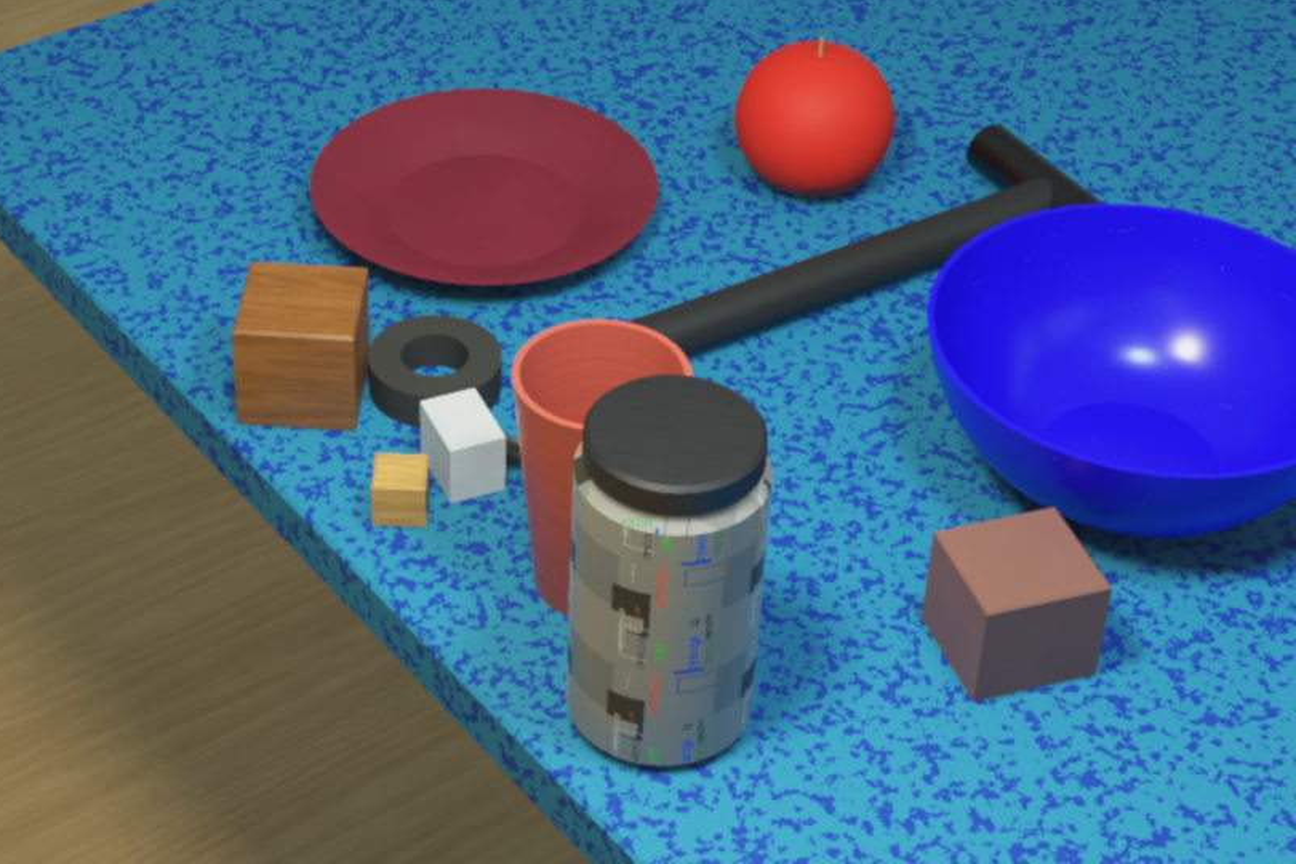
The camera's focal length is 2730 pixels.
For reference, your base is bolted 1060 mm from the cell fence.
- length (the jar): 158 mm
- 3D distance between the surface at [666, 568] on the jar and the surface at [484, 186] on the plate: 429 mm
